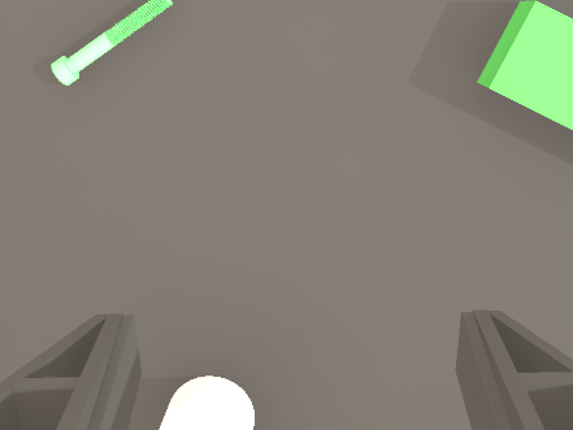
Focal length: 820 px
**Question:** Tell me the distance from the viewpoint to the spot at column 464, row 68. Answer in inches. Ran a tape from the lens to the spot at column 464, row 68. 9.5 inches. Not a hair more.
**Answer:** 9.5 inches.

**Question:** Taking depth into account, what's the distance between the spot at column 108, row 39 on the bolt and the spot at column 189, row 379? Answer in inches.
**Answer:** Around 4.4 inches.

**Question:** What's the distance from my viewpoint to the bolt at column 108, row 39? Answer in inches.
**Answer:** Around 9.4 inches.

